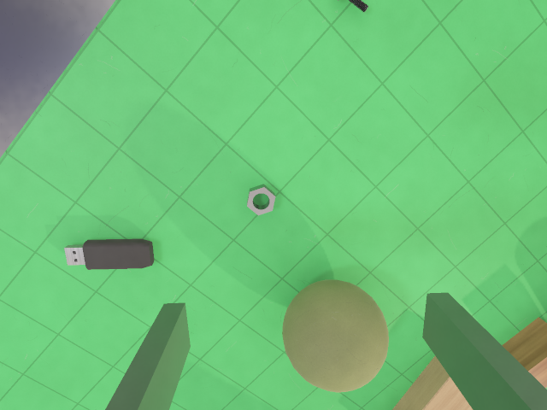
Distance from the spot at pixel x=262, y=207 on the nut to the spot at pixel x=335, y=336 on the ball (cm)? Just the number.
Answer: 8
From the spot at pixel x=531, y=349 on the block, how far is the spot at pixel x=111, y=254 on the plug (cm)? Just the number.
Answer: 30
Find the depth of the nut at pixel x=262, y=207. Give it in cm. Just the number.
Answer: 20
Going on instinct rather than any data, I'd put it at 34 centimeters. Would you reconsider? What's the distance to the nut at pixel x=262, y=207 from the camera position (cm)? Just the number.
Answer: 20
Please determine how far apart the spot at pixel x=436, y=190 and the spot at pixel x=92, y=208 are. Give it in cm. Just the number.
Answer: 22
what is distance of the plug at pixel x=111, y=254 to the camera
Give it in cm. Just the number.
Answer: 20
